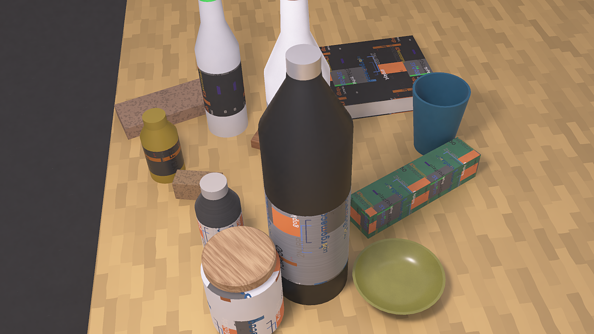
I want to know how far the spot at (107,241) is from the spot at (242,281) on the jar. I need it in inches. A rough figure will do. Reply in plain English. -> My estimate is 10in.
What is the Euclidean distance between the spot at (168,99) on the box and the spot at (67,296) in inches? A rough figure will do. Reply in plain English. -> Close to 31in.
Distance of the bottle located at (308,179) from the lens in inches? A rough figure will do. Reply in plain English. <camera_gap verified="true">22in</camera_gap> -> That's 22in.
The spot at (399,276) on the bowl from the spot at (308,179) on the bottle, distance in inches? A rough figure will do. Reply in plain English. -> 9in
